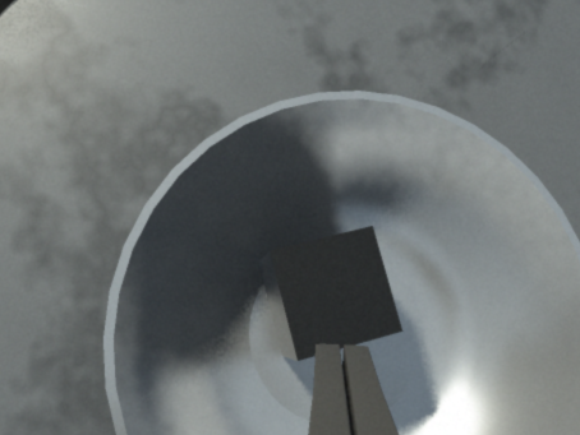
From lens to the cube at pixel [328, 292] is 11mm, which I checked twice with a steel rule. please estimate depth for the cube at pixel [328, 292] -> Roughly 209mm. The 11mm figure must have the wrong number or unit.
